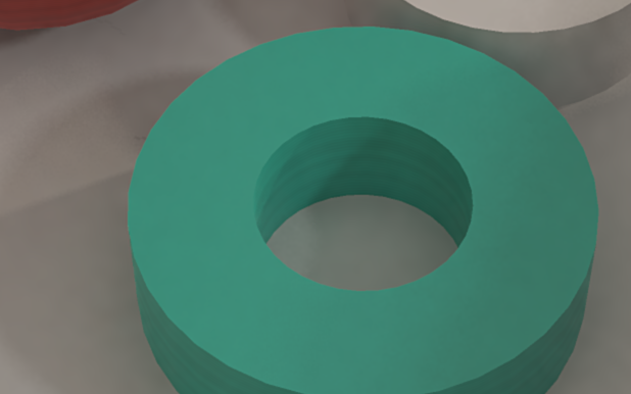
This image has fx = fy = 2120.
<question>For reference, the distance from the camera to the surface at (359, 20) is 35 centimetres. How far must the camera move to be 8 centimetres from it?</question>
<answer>27 centimetres</answer>
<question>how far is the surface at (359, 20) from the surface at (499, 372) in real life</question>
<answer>about 8.1 centimetres</answer>
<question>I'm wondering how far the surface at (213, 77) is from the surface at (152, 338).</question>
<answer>about 4.2 centimetres</answer>
